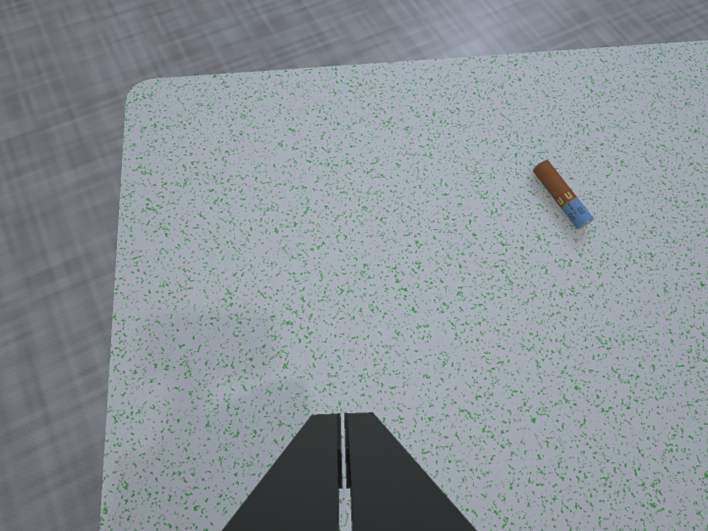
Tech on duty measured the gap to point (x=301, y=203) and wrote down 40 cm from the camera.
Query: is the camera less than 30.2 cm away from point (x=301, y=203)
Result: No.
